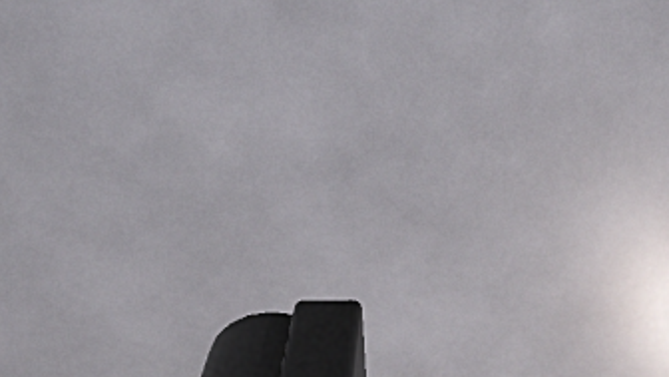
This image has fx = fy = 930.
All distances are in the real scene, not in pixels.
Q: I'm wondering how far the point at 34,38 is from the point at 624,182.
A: 21.9cm
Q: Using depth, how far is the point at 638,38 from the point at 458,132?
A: 7.2cm
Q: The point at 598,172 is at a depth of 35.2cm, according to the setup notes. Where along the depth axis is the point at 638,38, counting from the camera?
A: 32.5cm
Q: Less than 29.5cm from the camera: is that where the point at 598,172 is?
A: no
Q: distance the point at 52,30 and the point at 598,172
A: 20.2cm
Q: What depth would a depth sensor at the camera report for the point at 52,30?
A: 31.9cm
